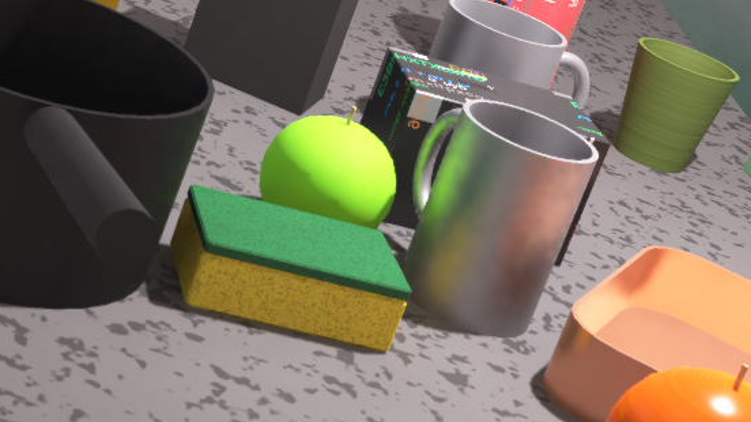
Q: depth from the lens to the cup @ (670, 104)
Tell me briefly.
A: The cup @ (670, 104) has a depth from the camera of 1.301m.
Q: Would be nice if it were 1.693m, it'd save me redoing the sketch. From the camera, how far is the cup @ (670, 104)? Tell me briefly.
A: The range from the camera to the cup @ (670, 104) is 1.301m.
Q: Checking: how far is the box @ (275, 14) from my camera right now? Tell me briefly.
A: The box @ (275, 14) sits 1.179m from the camera.
